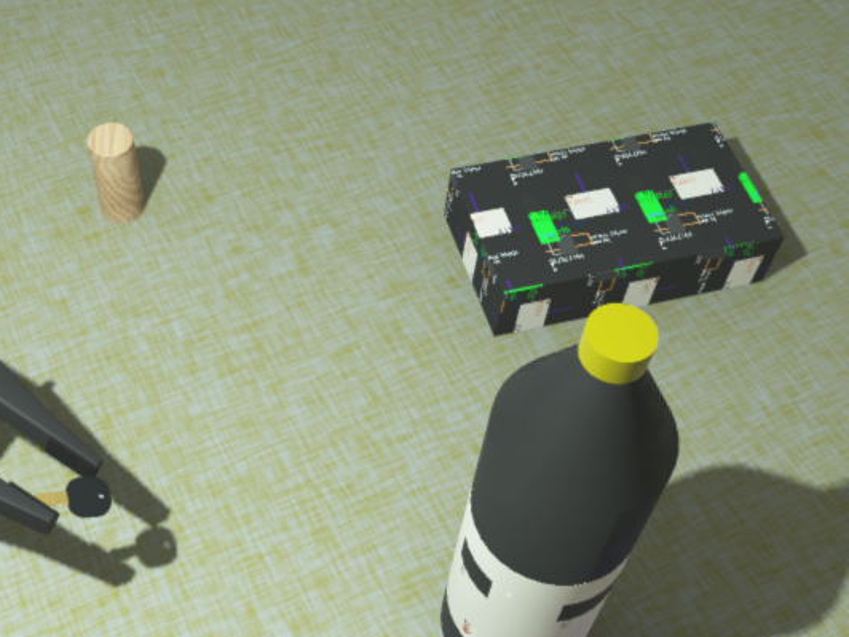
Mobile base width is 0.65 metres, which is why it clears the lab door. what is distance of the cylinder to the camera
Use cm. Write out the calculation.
Actual span ≈ 7.9 cm
Edge pixels: (107, 123), (124, 222)
Span in pixels = √((124 − 107)² + (222 − 123)²) = 100 px
Focal length ≈ 1210 px
Distance from the camera = focal length × actual span / span in pixels = 1210 × 7.9 / 100 = 95.6 cm
